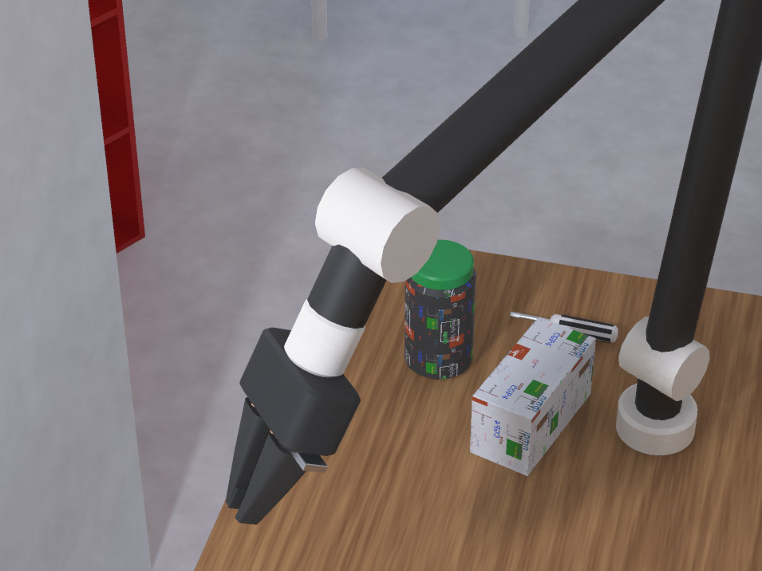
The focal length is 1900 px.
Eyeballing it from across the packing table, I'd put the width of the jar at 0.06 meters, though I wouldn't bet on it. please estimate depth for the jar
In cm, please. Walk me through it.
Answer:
Actual size ~ 6.8 cm
Opposite edges: (405, 308), (474, 311)
Apparent size = sqrt((474 - 405)**2 + (311 - 308)**2) = 69 px
Distance = focal length * actual size / apparent size = 1900 * 6.8 / 69 = 187.2 cm
